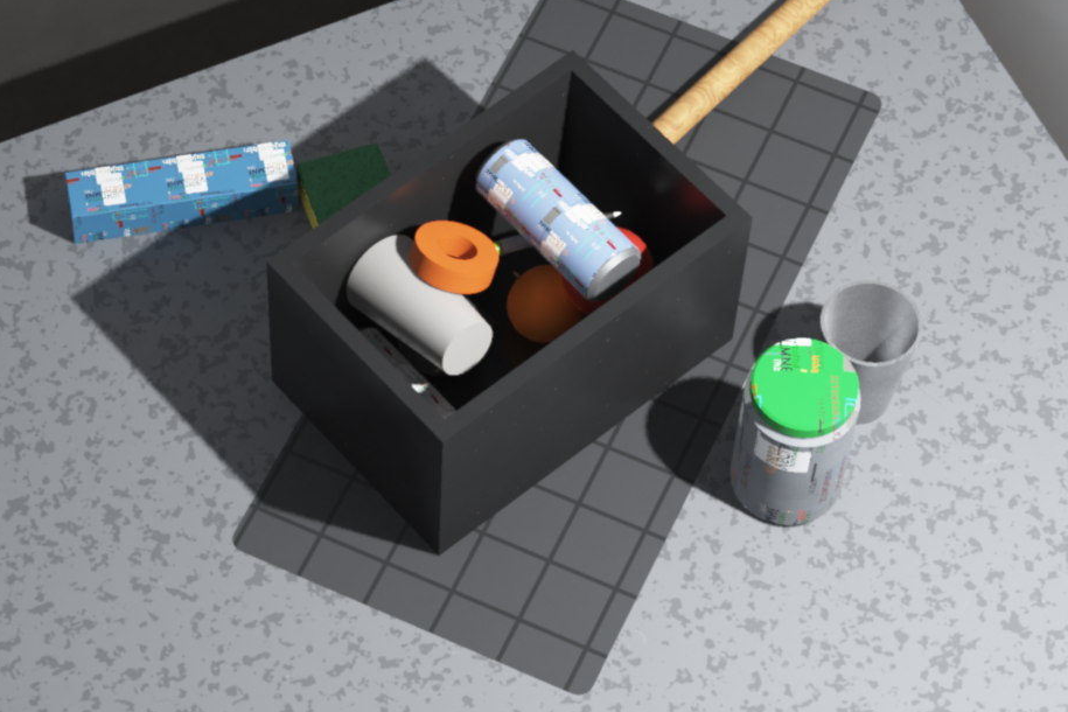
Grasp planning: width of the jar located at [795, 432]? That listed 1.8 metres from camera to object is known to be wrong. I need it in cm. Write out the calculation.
Depth ≈ 255.0 cm
Opposite edges: (739, 420), (851, 443)
Size in pixels = √((851 − 739)² + (443 − 420)²) = 114 px
Focal length ≈ 3500 px
Physical size = depth × size in pixels ÷ focal length = 255.0 × 114 ÷ 3500 = 8.3 cm
